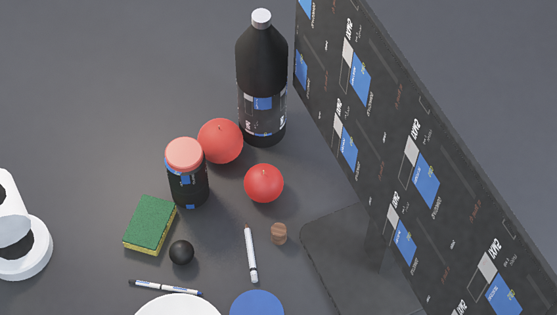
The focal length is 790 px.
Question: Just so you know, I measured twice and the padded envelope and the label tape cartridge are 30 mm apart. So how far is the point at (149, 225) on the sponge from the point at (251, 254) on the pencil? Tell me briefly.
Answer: Around 180 mm, point to point.

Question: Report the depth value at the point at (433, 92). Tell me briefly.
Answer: It's 1534 mm away.

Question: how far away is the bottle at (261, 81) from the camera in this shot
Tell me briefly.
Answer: Depth: 1291 mm.

